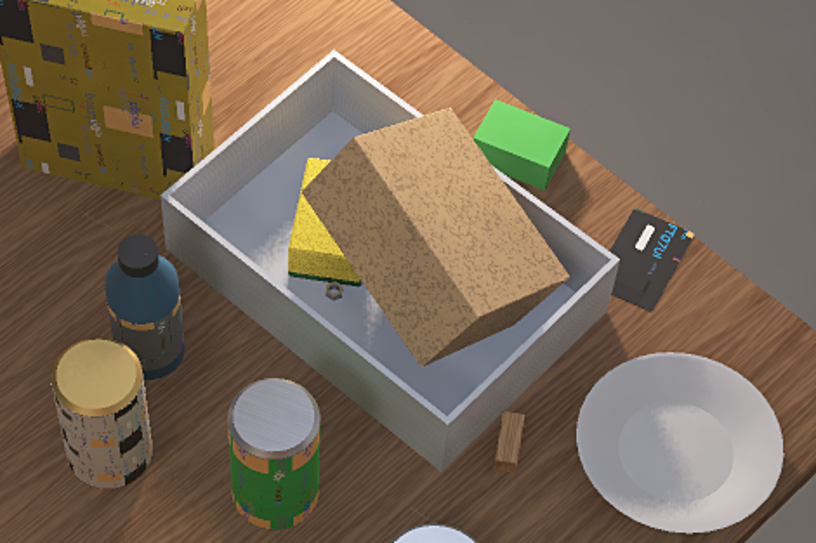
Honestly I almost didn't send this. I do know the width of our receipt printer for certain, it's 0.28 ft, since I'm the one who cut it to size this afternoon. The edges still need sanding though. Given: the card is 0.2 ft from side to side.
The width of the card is 0.2 ft.
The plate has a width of 0.6 ft.
